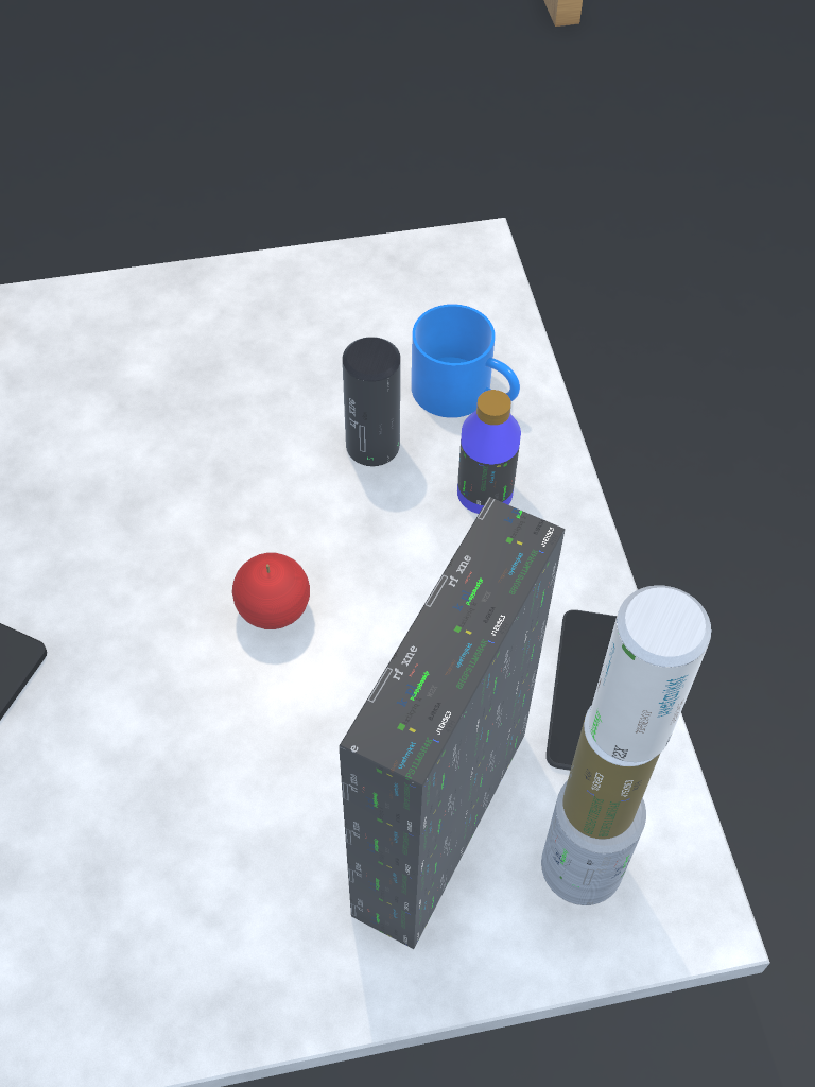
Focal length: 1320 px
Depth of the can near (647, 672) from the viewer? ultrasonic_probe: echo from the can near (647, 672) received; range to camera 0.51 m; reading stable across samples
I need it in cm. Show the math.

Distance from the camera = 51.0 cm (your figure)
So the depth is 51.0 cm.
